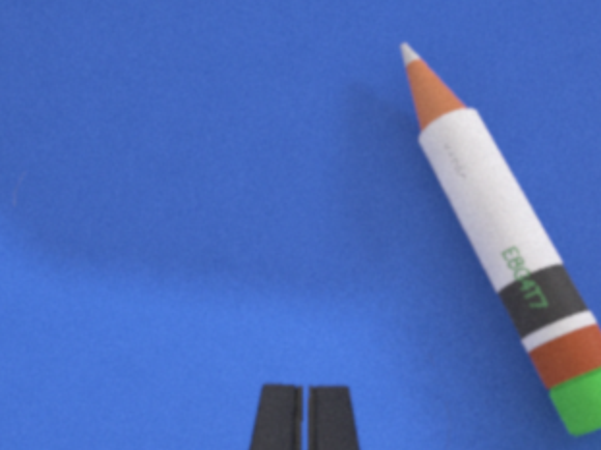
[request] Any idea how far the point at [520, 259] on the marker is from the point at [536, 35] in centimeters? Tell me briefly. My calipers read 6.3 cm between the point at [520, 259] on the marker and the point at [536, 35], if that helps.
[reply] 6.3 centimetres, as you mentioned.
